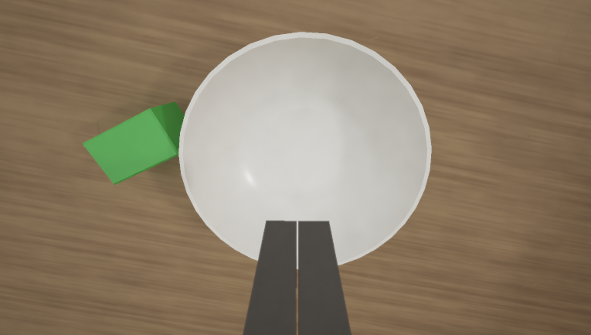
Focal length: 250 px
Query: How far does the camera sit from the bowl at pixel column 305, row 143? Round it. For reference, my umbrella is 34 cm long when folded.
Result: 23 cm
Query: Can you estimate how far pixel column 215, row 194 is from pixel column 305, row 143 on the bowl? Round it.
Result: 9 cm
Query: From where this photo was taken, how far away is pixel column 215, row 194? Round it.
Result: 22 cm
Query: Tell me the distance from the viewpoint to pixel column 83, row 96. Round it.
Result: 23 cm
